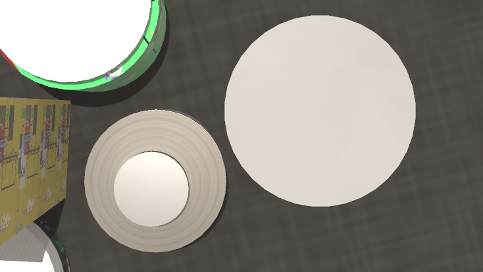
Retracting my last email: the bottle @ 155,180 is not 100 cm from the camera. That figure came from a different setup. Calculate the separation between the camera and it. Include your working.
Real span ≈ 6.2 cm
Opposite edges: (87, 199), (223, 162)
Span in pixels = √((223 - 87)² + (199 - 162)²) = 141 px
Focal length ≈ 1200 px
Depth = focal length · real span / span in pixels = 1200 · 6.2 / 141 = 52.8 cm
